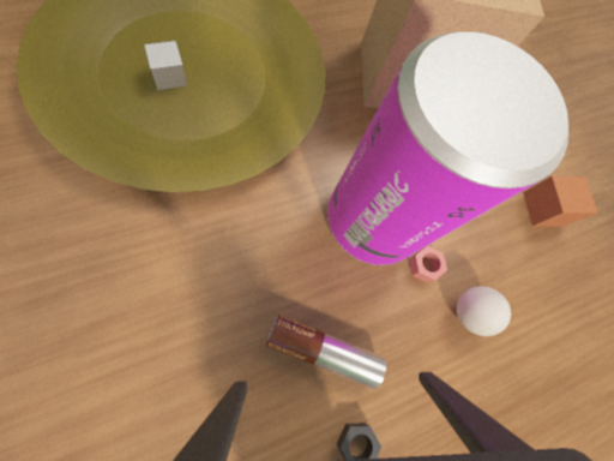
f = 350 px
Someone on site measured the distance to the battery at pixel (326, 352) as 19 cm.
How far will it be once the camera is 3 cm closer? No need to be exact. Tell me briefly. It works out to 16 cm.
